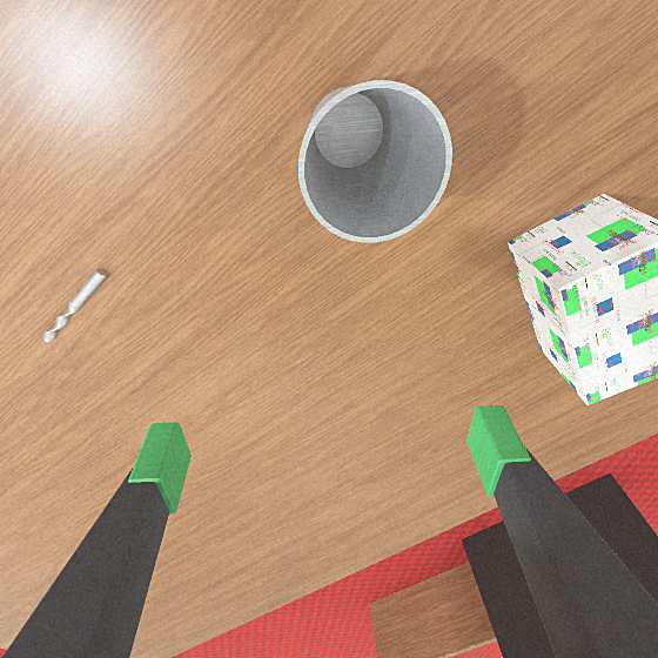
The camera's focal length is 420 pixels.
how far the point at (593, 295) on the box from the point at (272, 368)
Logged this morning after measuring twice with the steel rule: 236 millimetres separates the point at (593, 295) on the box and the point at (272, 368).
236 millimetres

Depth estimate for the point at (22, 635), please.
approx. 71 millimetres

